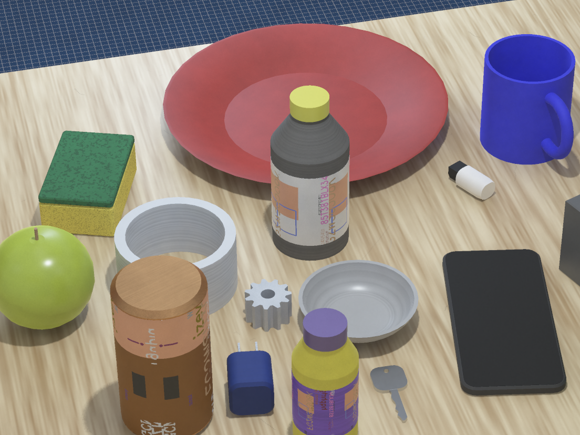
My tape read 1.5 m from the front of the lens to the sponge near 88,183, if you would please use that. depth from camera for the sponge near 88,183 1.5 m.
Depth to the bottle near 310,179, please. It's 1.43 m away.
